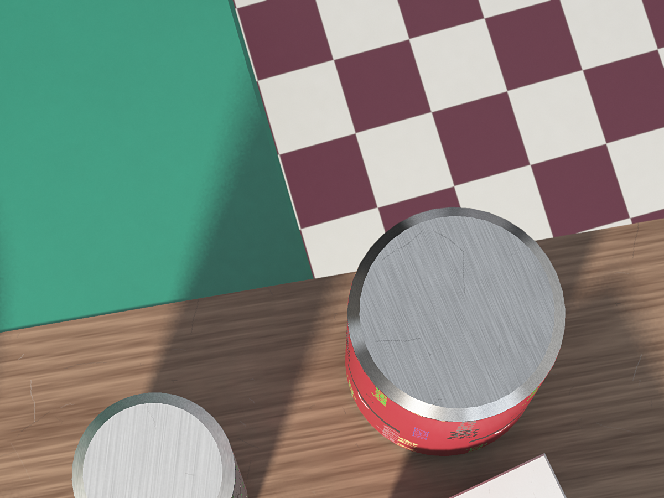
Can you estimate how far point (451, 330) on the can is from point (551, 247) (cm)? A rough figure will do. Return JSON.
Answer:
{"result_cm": 13}
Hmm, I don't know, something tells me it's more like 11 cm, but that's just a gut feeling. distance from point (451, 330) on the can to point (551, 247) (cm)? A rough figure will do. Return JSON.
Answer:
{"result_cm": 13}
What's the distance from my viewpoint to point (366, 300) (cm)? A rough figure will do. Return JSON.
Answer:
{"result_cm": 77}
